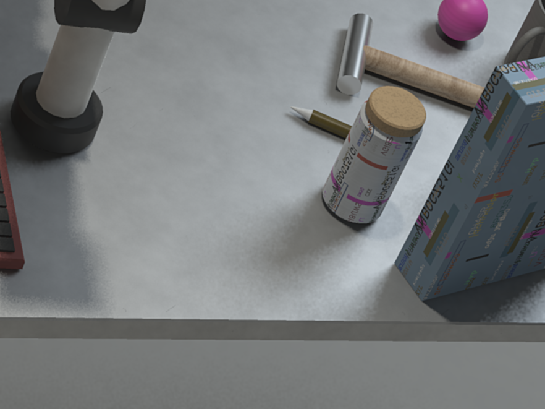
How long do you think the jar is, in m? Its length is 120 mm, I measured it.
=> I'll go with the given 0.12 m.
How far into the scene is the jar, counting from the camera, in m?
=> Depth: 2.05 m.
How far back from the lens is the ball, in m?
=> 2.29 m.
